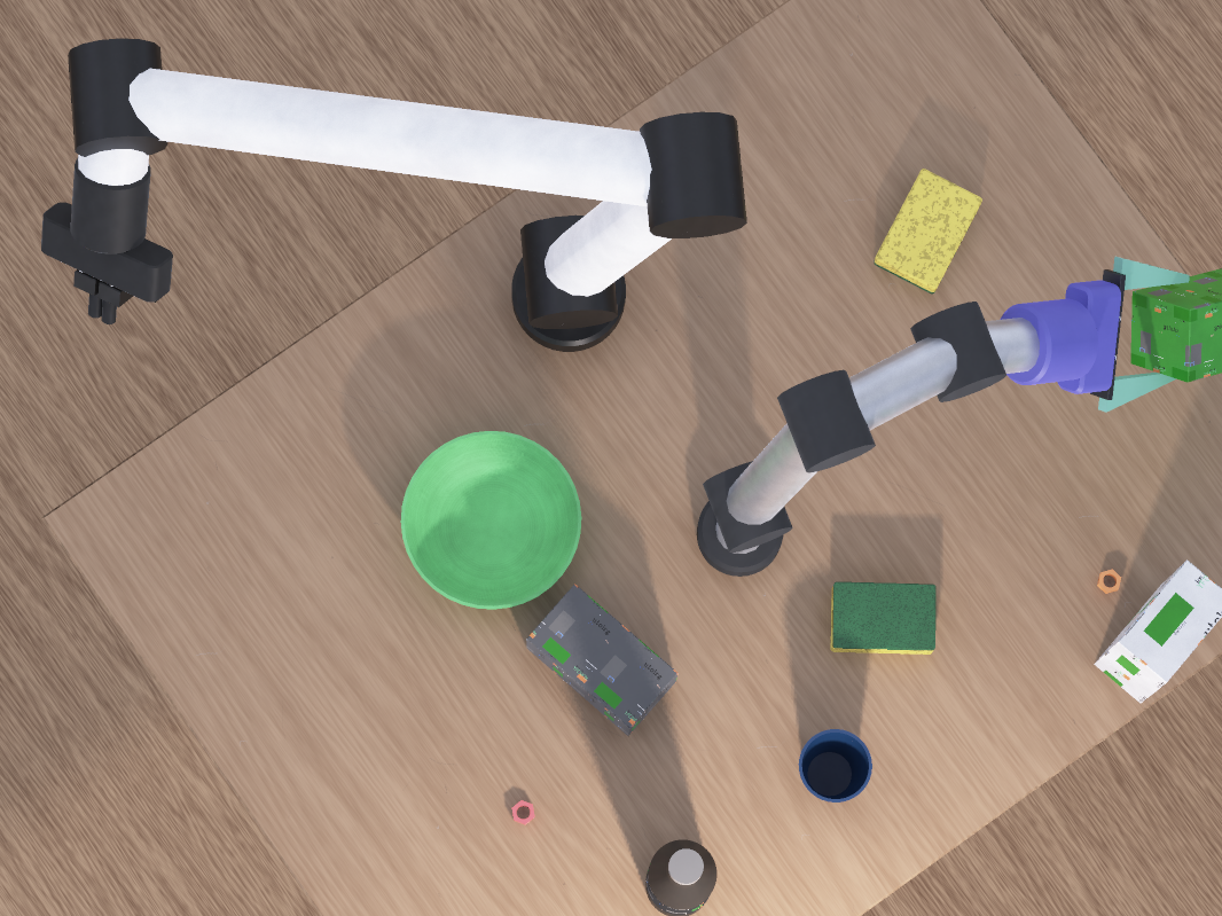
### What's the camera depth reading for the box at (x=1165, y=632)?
3.71 m.

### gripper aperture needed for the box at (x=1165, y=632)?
0.06 m.

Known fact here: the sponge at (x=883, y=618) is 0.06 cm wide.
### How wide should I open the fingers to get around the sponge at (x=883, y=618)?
0.06 cm can't be right. It looks like about 0.06 m.

